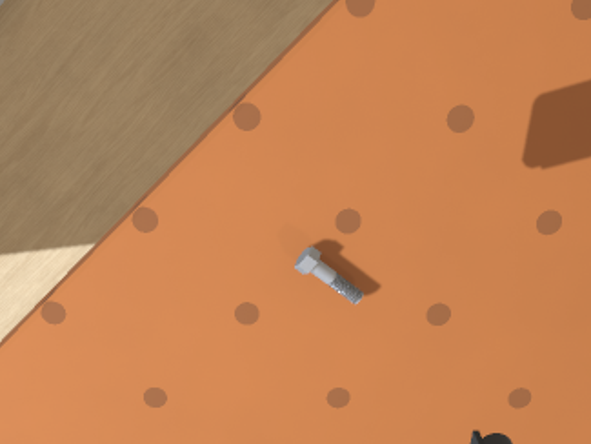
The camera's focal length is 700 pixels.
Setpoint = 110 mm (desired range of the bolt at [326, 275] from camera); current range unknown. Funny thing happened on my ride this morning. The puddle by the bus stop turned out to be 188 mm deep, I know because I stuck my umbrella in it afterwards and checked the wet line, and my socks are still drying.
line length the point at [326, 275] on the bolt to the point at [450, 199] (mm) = 54
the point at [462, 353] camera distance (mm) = 285
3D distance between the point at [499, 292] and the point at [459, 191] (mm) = 45
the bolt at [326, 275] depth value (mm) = 265
